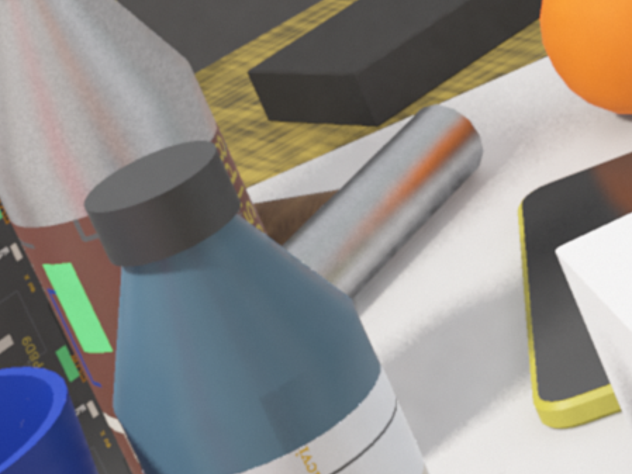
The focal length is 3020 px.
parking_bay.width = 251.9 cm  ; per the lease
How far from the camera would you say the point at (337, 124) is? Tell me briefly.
The point at (337, 124) sits about 108.7 cm away.
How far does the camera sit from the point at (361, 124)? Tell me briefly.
Somewhere near 107.4 cm.
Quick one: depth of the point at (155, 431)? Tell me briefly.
Roughly 62.1 cm from the viewpoint.
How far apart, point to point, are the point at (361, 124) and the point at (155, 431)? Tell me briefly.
Roughly 46.2 cm.
